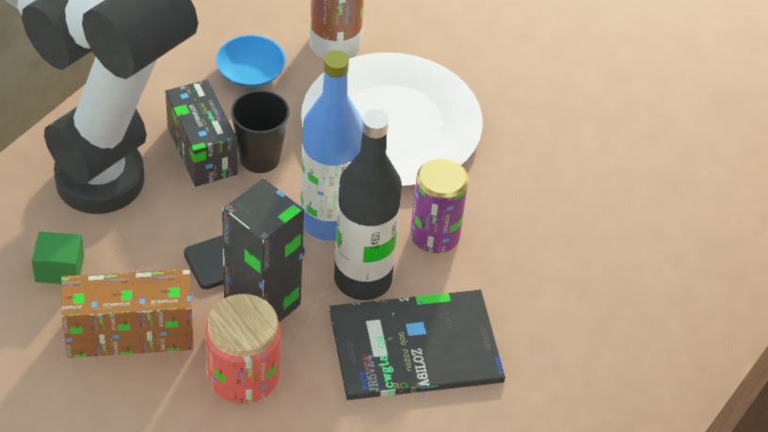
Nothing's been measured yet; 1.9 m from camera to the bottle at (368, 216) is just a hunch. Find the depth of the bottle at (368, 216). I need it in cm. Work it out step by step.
Physical span ≈ 7.4 cm
Edge pixels: (338, 202), (399, 206)
Span in the image = √((399 − 338)² + (206 − 202)²) = 61 px
Focal length ≈ 1640 px
Depth = focal length × physical span ÷ span in the image = 1640 × 7.4 ÷ 61 = 199.0 cm
